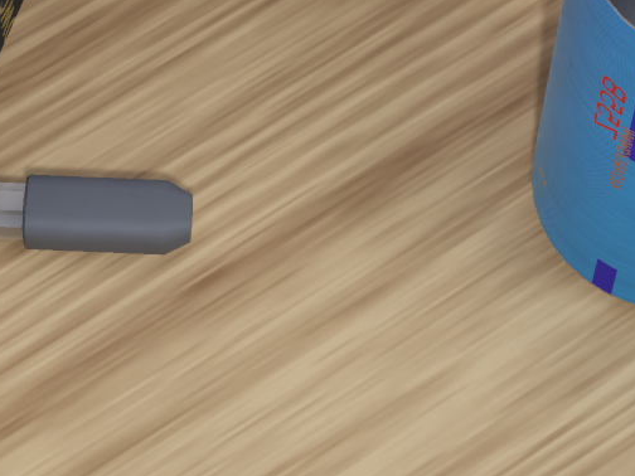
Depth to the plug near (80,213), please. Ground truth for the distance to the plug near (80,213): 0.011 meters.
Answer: 0.011 meters can't be right. It looks like about 0.686 meters.
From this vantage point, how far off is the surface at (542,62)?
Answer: 0.722 meters
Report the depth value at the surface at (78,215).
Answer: 0.686 meters
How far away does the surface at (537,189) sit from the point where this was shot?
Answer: 0.693 meters
